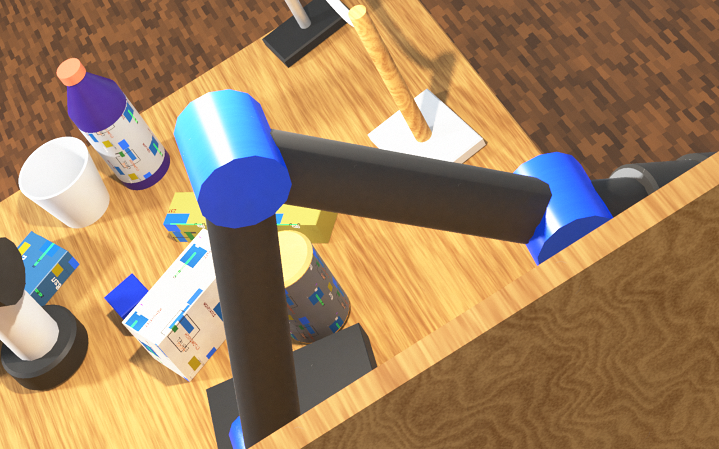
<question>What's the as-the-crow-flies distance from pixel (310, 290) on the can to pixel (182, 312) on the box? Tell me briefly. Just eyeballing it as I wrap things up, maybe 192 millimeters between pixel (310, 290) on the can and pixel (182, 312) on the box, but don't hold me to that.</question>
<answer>147 millimeters or so.</answer>
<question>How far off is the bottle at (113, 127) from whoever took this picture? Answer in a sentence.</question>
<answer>That's 1788 millimeters.</answer>
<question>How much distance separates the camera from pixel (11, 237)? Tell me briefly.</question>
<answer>Roughly 1907 millimeters from the viewpoint.</answer>
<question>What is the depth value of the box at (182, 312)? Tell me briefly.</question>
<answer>About 1625 millimeters from the camera.</answer>
